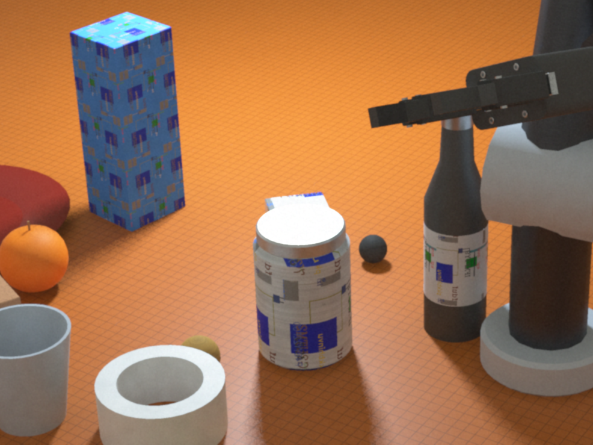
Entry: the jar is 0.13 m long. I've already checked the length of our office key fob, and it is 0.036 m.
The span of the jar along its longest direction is 0.13 m.
